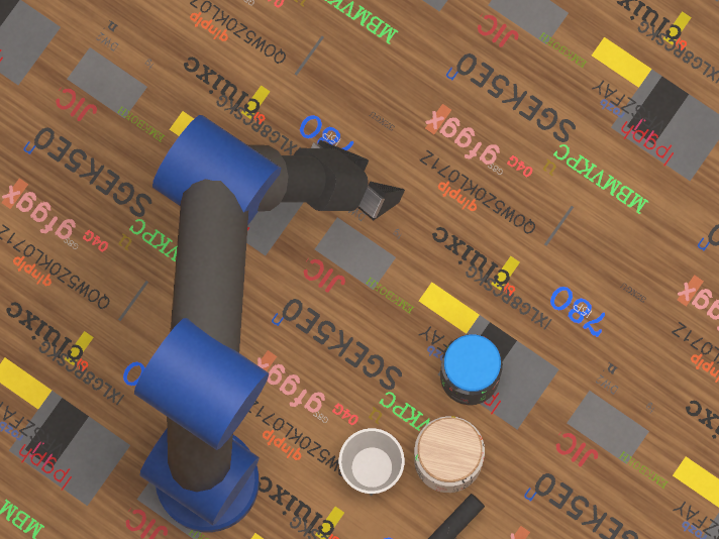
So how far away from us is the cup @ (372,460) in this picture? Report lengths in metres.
~3.74 metres
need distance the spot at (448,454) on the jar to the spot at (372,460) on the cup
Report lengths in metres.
~0.14 metres
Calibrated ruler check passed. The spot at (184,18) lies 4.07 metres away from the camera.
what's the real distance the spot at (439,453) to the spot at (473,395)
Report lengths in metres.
~0.08 metres
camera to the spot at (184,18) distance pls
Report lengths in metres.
4.07 metres
